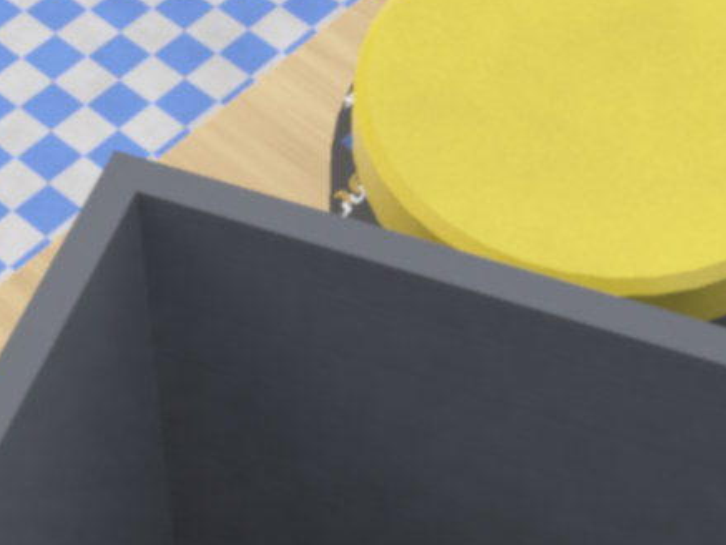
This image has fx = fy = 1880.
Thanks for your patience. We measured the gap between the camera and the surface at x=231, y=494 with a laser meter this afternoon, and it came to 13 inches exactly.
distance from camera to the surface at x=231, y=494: 13 inches
